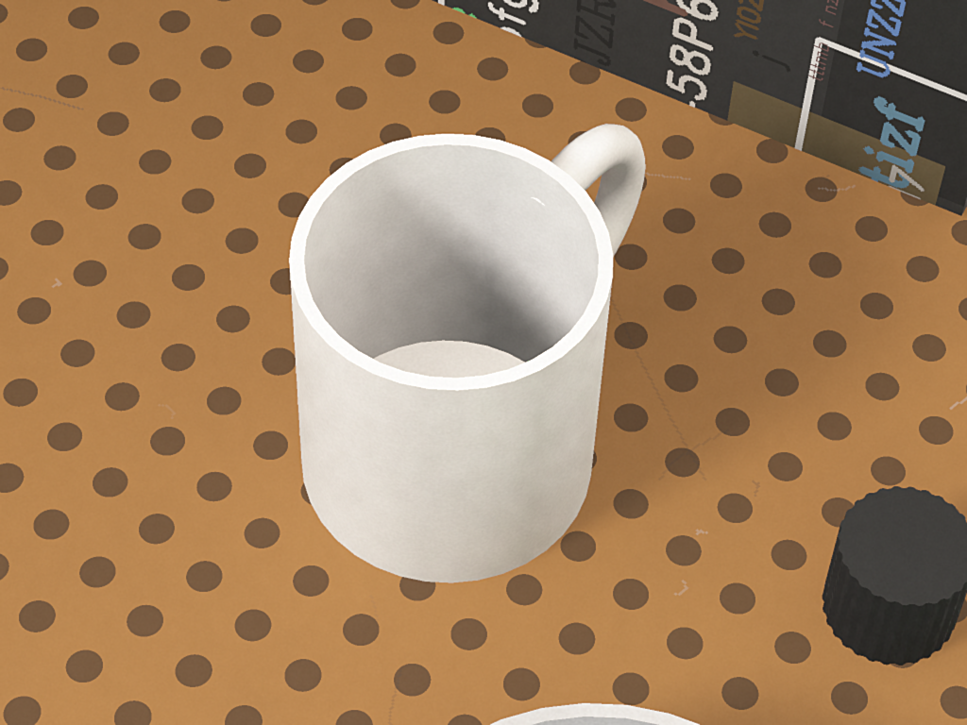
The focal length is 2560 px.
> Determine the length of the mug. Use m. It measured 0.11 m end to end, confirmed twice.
0.11
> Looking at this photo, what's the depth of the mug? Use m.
0.66
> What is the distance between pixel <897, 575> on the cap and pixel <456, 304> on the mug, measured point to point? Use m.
0.13
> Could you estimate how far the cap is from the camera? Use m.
0.61
